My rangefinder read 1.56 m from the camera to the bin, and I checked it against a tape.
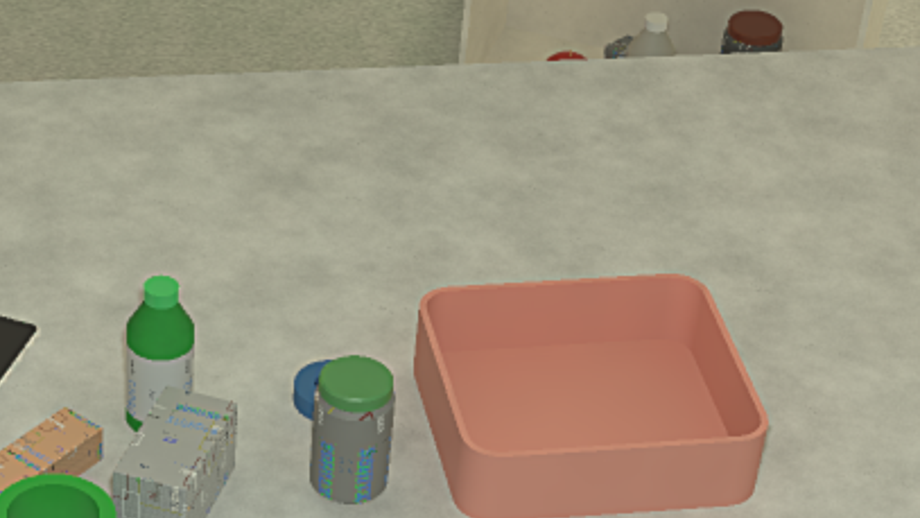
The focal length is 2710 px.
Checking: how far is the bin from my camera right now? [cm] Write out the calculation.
Distance ≈ 156.0 cm, as given
Answer: 156.0 cm
